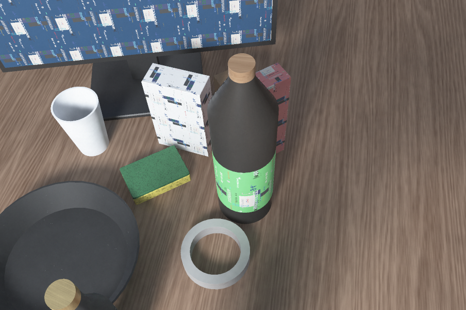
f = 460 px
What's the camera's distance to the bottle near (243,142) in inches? 21.6 inches
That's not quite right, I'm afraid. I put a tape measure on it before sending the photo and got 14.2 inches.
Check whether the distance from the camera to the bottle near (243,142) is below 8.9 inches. nope
